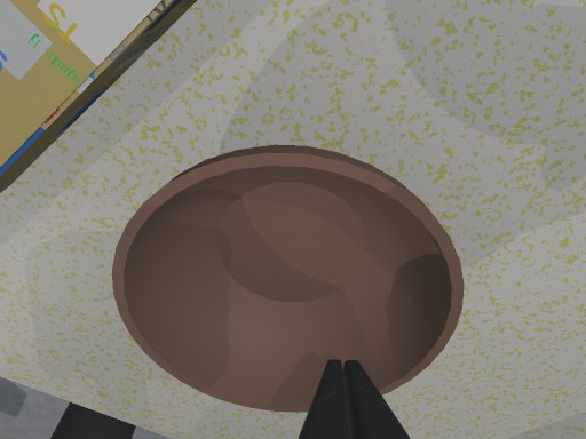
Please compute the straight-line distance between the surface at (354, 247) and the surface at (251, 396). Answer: 0.06 metres.
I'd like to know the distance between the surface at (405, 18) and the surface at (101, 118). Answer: 0.09 metres.
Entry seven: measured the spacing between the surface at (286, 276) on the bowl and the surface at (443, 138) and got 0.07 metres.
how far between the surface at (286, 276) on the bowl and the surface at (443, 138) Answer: 0.07 metres.
